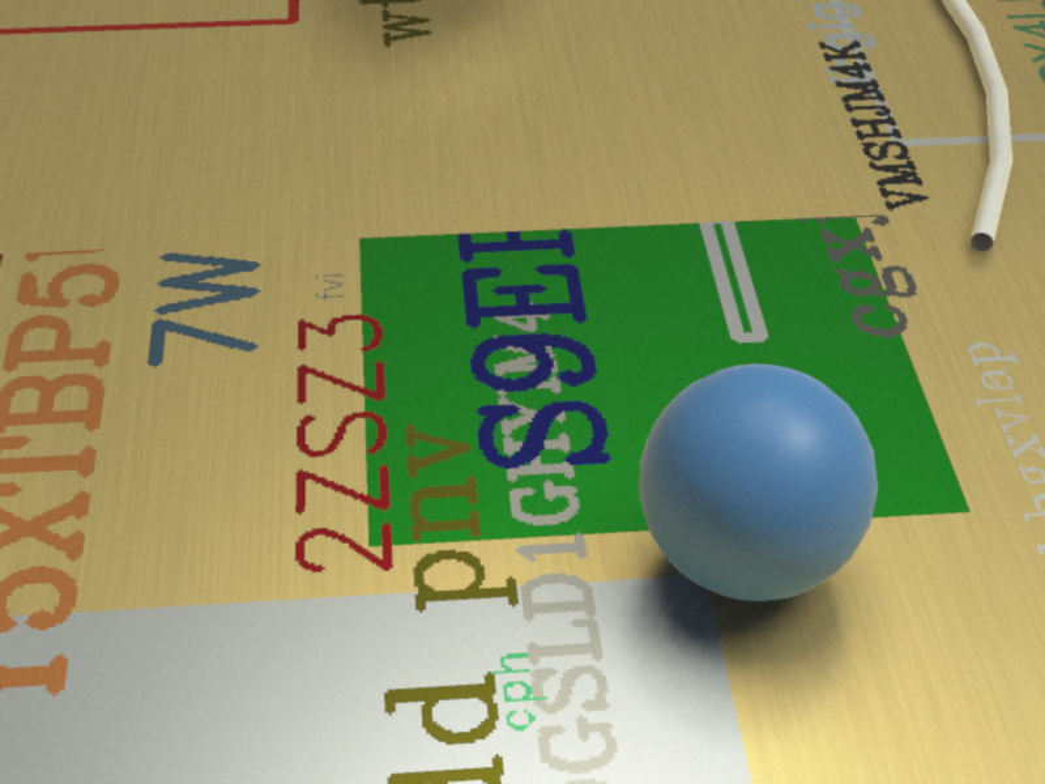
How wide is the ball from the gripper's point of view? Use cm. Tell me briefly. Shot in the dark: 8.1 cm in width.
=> The span of the ball from edge to edge is 4.1 cm.
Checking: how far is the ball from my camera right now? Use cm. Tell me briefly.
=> The distance between the lens and the ball is 29.1 cm.
